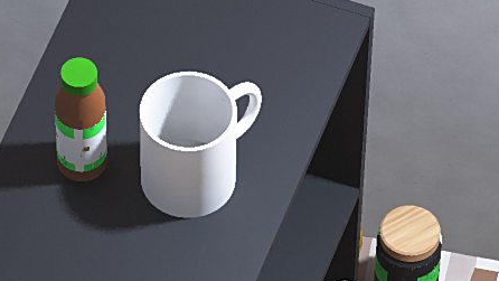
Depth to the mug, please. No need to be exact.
365 cm
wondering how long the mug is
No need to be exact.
12 cm
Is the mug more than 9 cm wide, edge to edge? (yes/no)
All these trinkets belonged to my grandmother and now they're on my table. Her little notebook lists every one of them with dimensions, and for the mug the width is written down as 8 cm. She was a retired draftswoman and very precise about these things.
no
